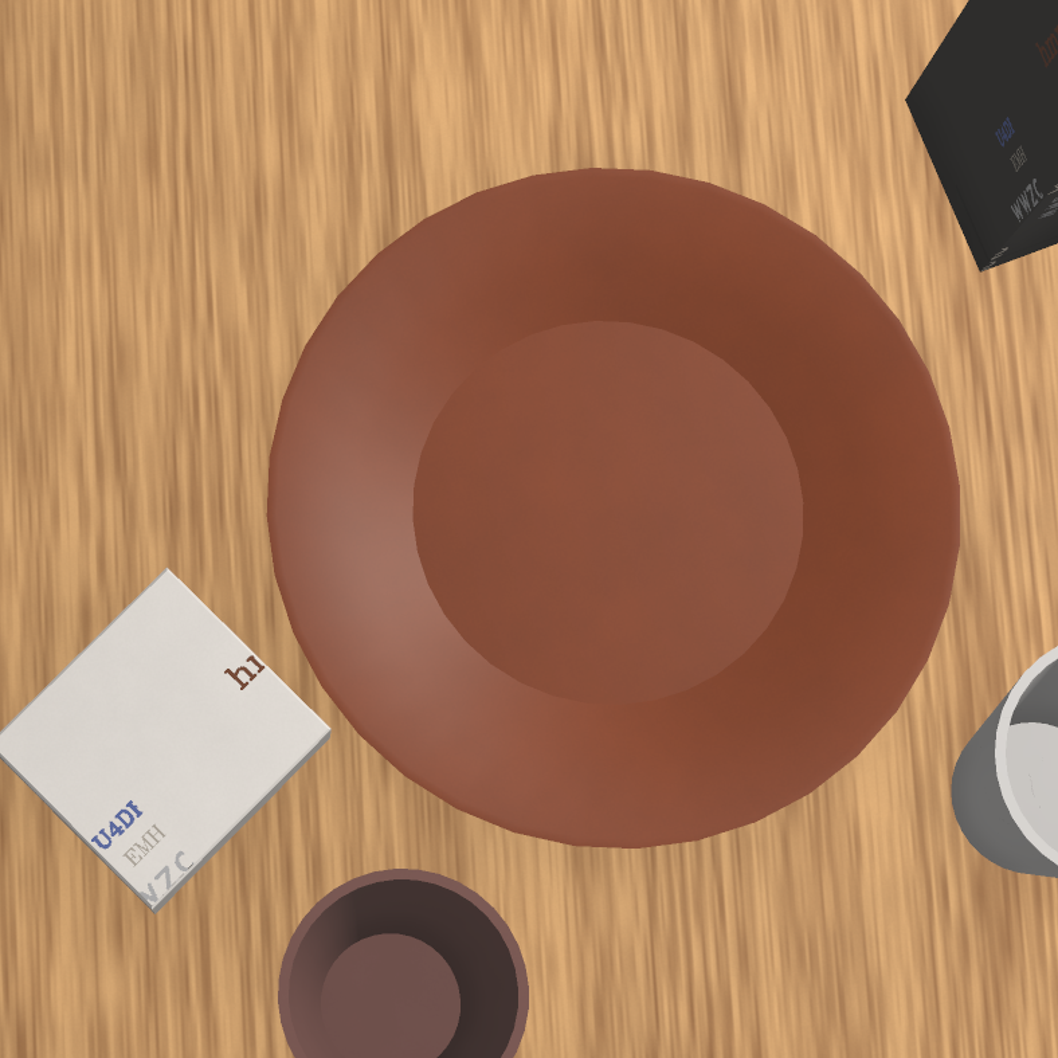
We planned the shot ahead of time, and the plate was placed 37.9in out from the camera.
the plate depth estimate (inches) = 37.9
